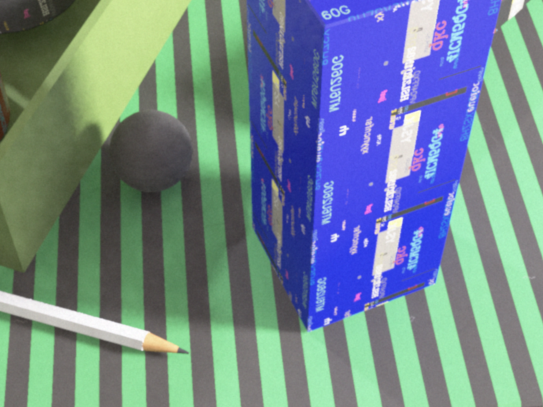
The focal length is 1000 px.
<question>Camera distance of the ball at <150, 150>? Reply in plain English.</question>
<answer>The camera depth at the ball at <150, 150> is 49.6 cm.</answer>
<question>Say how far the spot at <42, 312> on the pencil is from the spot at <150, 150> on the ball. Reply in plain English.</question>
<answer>Going straight from the spot at <42, 312> on the pencil to the spot at <150, 150> on the ball covers 9.4 cm.</answer>
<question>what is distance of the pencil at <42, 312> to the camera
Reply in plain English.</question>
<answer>Relative to the camera, the pencil at <42, 312> sits at a depth of 47.1 cm.</answer>
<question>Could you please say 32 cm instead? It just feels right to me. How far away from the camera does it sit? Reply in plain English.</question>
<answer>The pencil at <42, 312> has a depth from the camera of 47.1 cm.</answer>
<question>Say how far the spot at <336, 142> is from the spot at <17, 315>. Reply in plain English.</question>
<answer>Between the spot at <336, 142> and the spot at <17, 315>, the distance is 19.3 cm.</answer>
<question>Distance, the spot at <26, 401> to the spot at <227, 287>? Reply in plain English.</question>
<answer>The direct distance between the spot at <26, 401> and the spot at <227, 287> works out to 10.8 cm.</answer>
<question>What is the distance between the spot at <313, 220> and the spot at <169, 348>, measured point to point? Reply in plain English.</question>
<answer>The Euclidean distance from the spot at <313, 220> to the spot at <169, 348> measures 10.4 cm.</answer>
